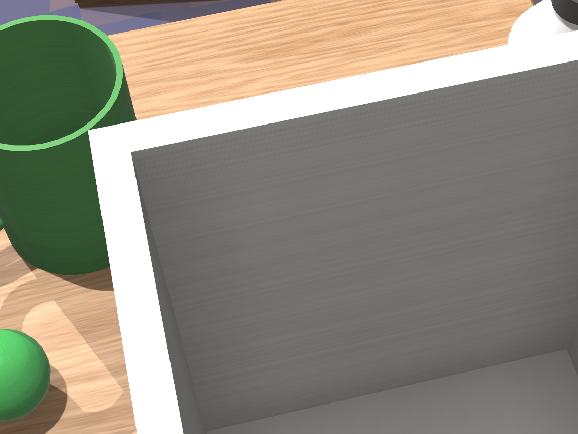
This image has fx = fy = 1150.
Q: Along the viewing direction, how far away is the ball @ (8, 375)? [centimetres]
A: 51.8
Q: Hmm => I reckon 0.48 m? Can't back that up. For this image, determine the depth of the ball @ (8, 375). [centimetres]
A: 51.8
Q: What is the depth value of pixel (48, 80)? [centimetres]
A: 58.2
